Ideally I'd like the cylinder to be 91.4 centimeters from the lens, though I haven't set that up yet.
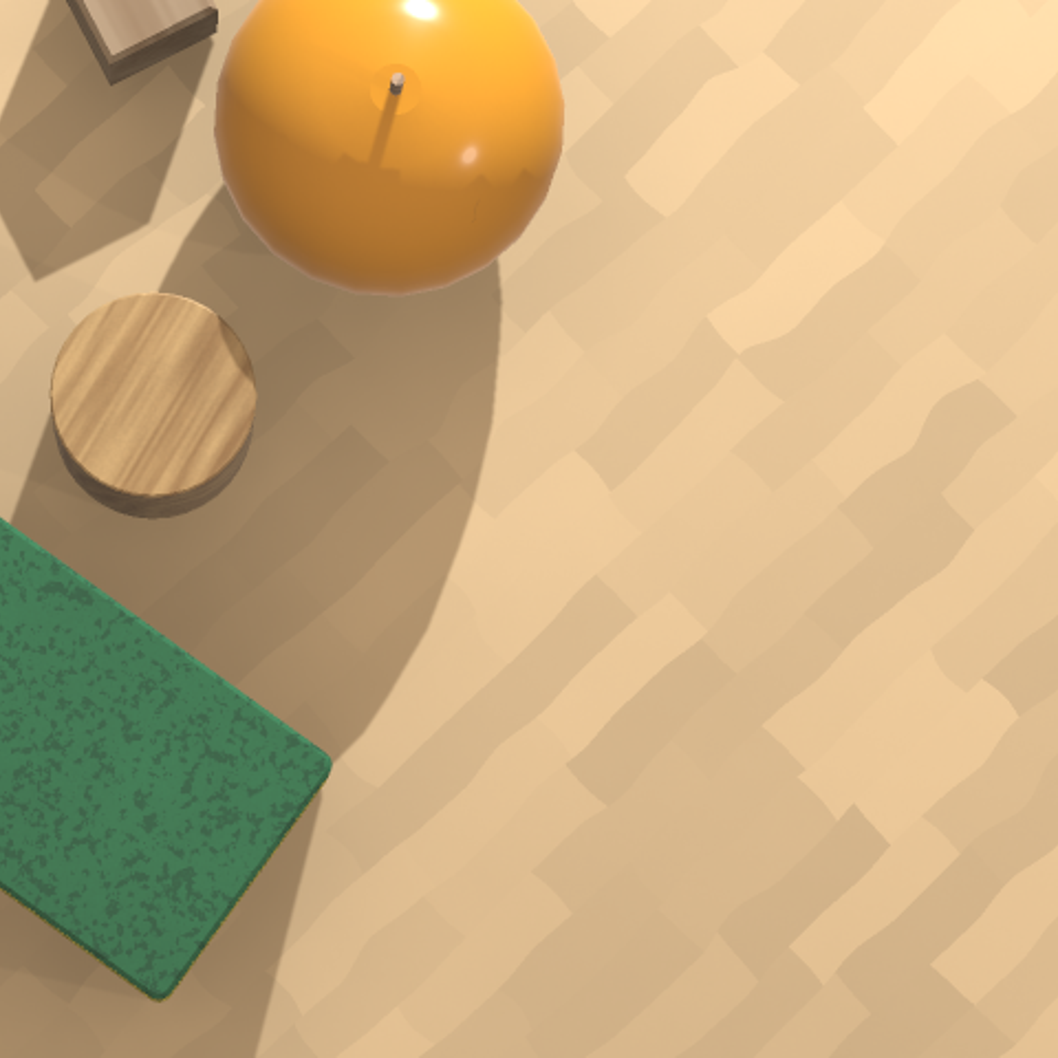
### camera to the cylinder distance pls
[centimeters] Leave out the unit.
104.5

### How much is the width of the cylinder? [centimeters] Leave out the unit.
4.1

